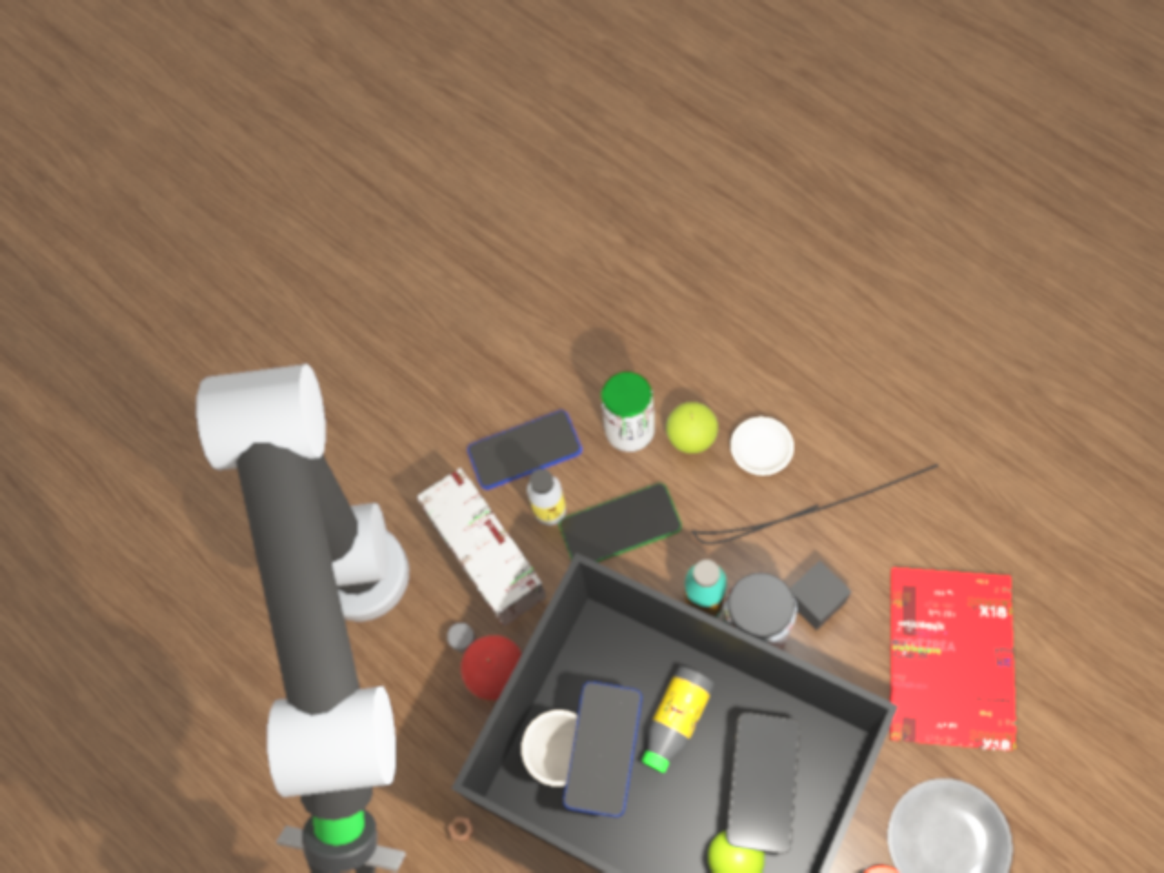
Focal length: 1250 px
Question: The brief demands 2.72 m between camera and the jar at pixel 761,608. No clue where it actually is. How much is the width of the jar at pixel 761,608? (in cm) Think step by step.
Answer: Distance from the camera: about 145.3 cm
Edges: (730, 590), (794, 620)
Size in the image = sqrt((794 - 730)^2 + (620 - 590)^2) = 71 px
Physical size = distance from the camera * size in the image / focal length = 145.3 * 71 / 1250 = 8.3 cm
